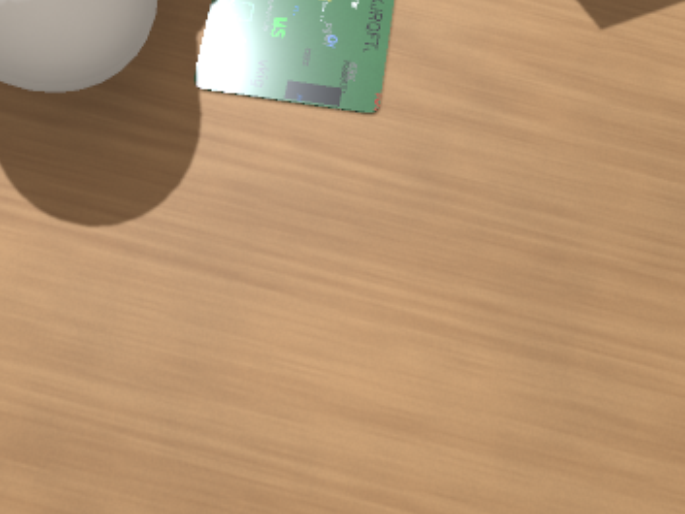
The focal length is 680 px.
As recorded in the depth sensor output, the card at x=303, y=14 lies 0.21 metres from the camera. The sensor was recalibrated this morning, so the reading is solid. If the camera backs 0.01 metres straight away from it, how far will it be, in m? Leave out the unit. 0.22
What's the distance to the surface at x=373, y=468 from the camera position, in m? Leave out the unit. 0.17
